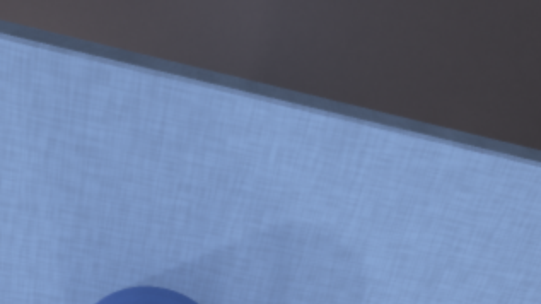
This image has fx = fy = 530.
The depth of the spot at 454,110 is 0.98 metres.
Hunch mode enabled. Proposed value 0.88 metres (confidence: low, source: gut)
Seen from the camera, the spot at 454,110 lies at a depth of 0.98 metres.
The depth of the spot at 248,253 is 0.27 metres.
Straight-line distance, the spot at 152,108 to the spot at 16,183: 0.08 metres.
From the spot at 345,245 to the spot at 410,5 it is 0.74 metres.
